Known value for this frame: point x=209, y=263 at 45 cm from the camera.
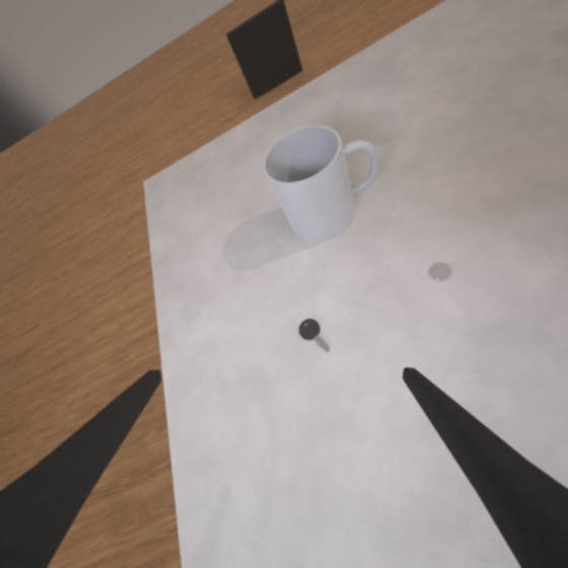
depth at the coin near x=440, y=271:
31.9 cm
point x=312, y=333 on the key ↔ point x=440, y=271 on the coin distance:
15.5 cm
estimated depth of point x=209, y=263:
45 cm
